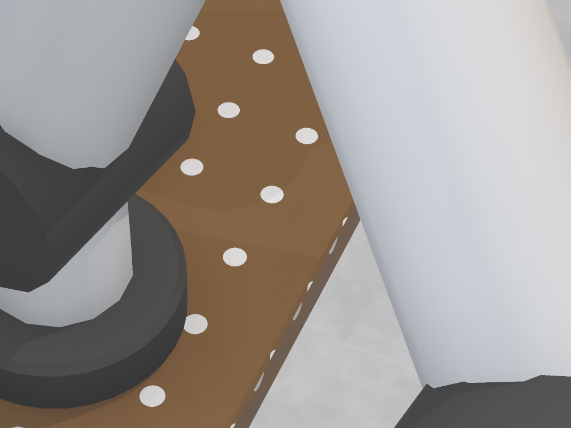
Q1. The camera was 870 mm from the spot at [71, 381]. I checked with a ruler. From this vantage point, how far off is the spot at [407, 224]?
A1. about 521 mm

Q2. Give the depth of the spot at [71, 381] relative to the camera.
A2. 870 mm

